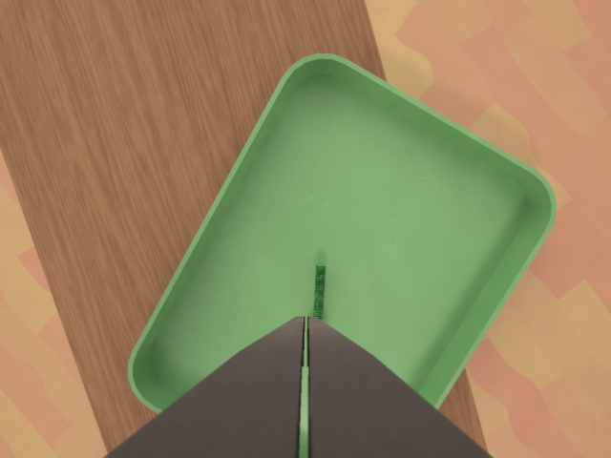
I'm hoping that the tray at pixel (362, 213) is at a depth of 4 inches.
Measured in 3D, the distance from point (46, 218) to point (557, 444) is 18 inches.
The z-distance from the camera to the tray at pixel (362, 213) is 10 inches.
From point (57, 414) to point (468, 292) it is 14 inches.
